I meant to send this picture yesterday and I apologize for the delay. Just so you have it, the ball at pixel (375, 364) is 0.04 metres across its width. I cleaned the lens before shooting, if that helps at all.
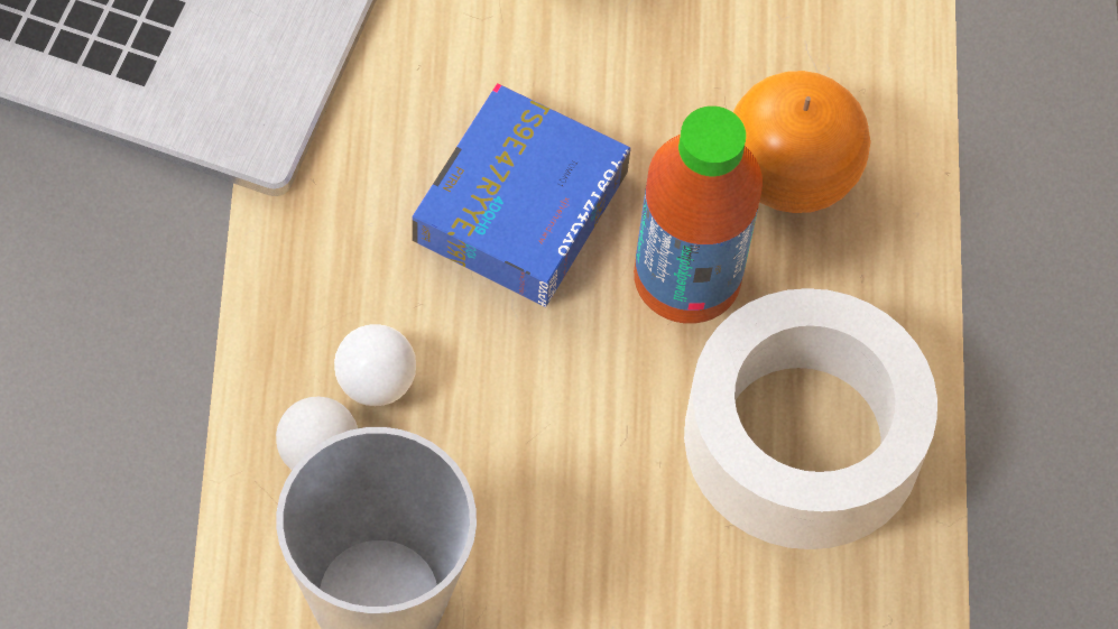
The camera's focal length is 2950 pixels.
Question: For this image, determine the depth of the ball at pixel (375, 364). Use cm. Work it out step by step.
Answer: Physical span = 4.0 cm (your figure)
Edges: (334, 364), (415, 364)
Span in pixels = 415 - 334 = 81 px
Depth = focal length * physical span / span in pixels = 2950 * 4.0 / 81 = 145.7 cm
